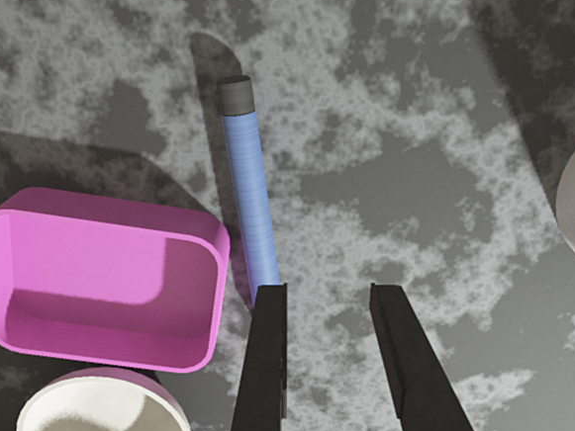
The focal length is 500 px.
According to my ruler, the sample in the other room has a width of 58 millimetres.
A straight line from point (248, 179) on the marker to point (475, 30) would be 112 millimetres long.
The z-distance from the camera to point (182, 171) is 231 millimetres.
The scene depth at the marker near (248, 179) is 217 millimetres.
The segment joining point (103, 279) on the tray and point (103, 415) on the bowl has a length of 91 millimetres.
